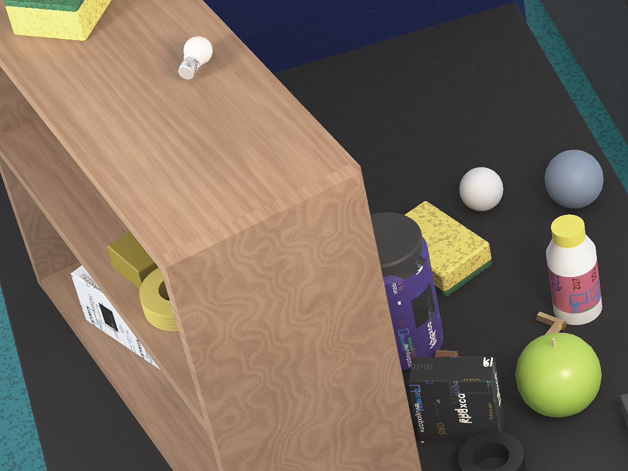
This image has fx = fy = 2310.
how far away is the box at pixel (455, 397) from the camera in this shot 2 meters.
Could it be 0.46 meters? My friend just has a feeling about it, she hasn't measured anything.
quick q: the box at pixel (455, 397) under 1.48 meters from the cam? No.
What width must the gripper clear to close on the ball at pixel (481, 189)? 0.04 meters.
